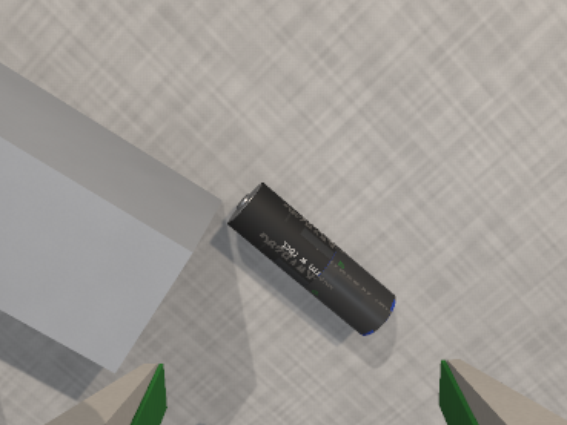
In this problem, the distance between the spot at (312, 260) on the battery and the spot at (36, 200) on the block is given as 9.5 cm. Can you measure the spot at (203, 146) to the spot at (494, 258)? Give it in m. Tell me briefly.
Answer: It comes to 0.126 meters.
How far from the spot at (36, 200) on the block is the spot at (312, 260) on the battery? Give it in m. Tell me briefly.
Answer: You said it's 0.095 meters.
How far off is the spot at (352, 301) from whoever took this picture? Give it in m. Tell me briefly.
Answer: Depth: 0.202 meters.
